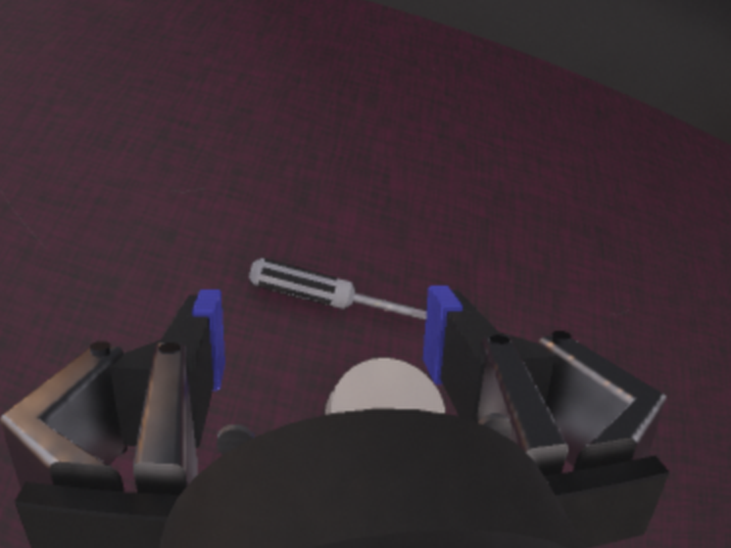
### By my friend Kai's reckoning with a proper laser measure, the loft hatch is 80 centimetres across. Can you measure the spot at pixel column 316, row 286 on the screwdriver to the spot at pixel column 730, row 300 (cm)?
Approx. 31.4 centimetres

